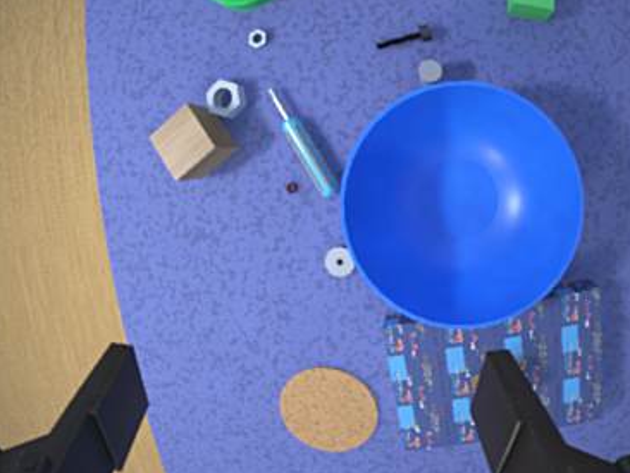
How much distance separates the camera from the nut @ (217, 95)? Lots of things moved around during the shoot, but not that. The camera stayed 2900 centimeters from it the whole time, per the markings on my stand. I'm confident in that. It looks closer to 40.7 centimeters, so I'd double-check that 2900 centimeters.
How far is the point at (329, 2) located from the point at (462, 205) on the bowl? 22.2 centimeters
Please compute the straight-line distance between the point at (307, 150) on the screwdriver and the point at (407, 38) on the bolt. 13.3 centimeters
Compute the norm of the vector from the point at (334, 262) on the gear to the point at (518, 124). 20 centimeters
